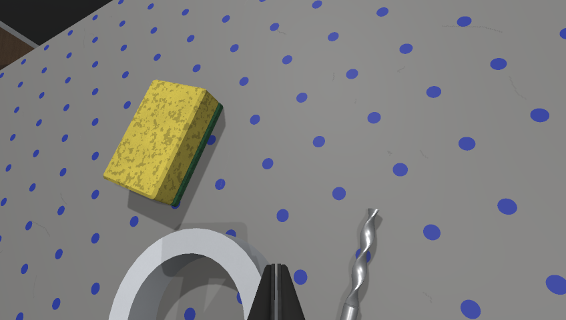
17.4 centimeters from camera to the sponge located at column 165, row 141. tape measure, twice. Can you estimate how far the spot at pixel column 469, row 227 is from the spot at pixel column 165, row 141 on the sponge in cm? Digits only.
15.5
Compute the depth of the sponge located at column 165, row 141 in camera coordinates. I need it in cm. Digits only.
17.4
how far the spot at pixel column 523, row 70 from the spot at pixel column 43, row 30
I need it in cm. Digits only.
52.1
